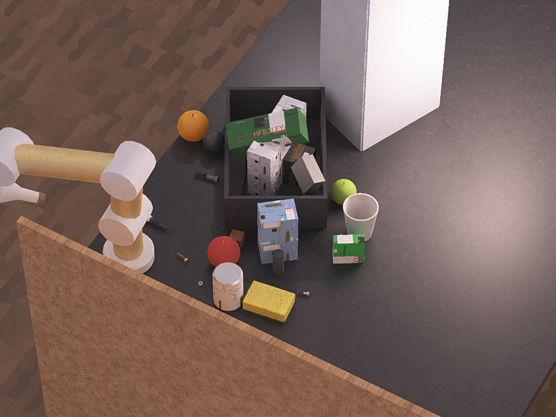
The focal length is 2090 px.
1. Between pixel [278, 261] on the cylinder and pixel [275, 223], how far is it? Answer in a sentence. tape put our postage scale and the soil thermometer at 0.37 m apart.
I'd say 0.11 m.
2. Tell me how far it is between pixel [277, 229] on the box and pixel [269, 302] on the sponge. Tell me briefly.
0.18 m
